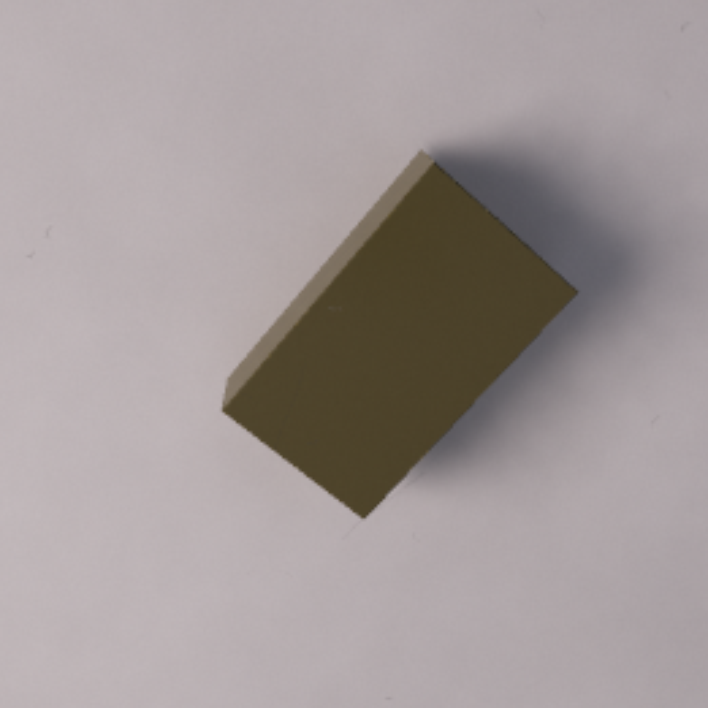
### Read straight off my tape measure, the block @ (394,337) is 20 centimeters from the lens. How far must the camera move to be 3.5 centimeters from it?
16.5 centimeters

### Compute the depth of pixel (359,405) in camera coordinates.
20.3 centimeters

